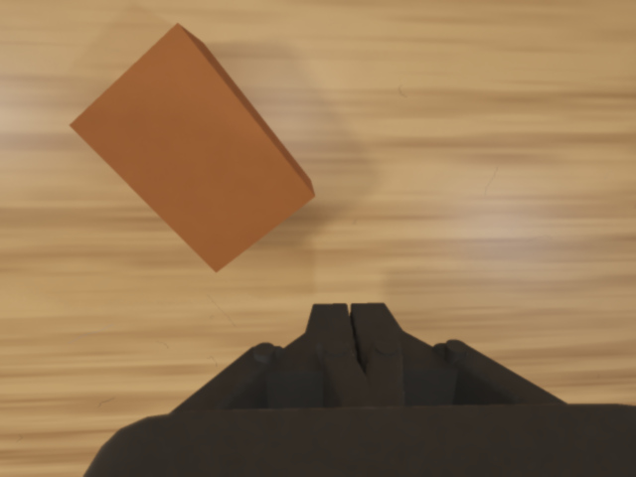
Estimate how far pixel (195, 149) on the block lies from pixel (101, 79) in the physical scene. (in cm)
4.1 cm
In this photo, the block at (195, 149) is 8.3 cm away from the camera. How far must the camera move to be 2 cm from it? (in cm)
6.3 cm
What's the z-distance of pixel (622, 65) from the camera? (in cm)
10.5 cm
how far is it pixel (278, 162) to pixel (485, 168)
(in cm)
7 cm
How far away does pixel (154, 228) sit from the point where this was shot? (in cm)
11.2 cm
